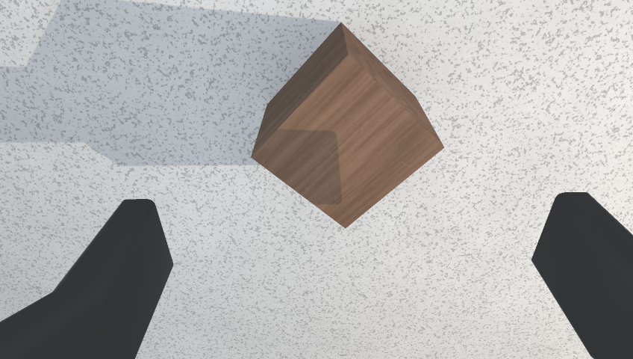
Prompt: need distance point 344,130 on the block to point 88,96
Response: 104 mm

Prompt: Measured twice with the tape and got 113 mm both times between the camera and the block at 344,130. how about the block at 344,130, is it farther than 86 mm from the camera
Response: yes

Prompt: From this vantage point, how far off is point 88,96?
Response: 153 mm

